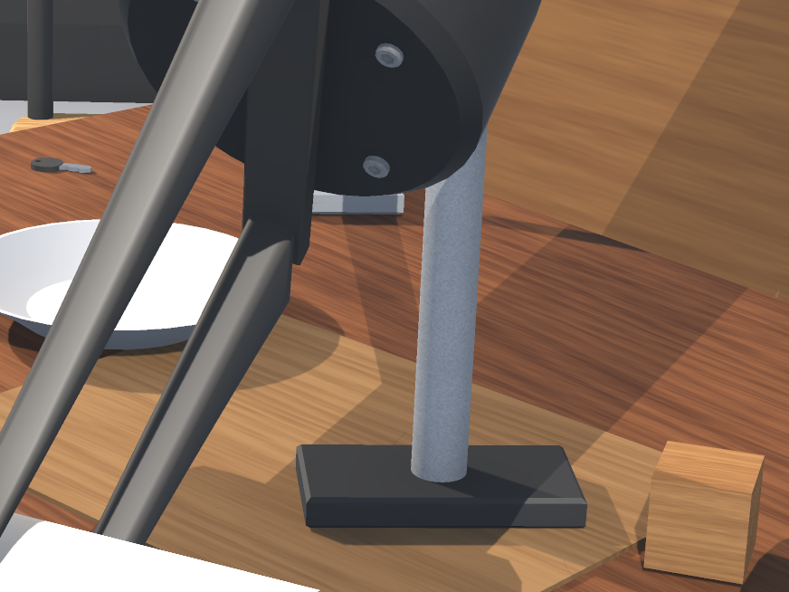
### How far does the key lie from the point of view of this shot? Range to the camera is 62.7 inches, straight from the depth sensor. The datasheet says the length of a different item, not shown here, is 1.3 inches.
62.7 inches

